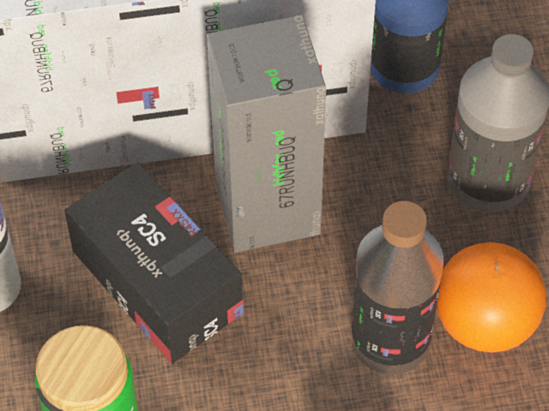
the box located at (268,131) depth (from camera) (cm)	122.5
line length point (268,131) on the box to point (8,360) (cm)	27.9
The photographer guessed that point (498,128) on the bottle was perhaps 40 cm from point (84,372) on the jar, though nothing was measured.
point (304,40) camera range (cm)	121.7
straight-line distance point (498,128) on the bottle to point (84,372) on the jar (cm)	36.7
